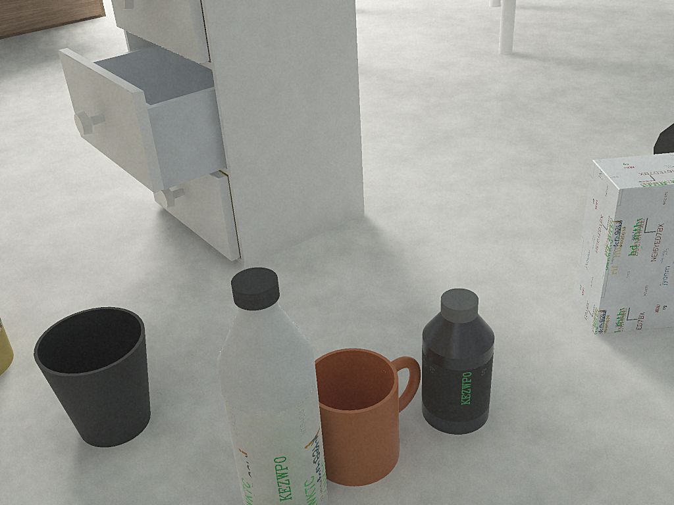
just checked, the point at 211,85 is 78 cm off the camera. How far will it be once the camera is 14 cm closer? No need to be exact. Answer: 64 cm
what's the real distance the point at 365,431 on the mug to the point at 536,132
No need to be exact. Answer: 59 cm
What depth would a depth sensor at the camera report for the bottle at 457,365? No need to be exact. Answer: 47 cm
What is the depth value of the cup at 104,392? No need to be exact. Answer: 47 cm
